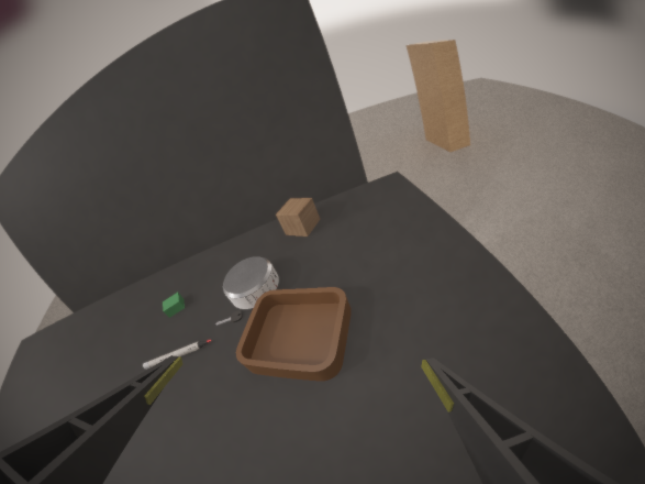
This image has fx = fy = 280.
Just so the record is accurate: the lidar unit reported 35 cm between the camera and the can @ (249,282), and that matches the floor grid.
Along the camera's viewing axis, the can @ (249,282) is 35 cm out.
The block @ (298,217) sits 42 cm from the camera.
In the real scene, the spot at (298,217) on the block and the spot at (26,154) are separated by 94 cm, point to point.
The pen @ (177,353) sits 32 cm from the camera.
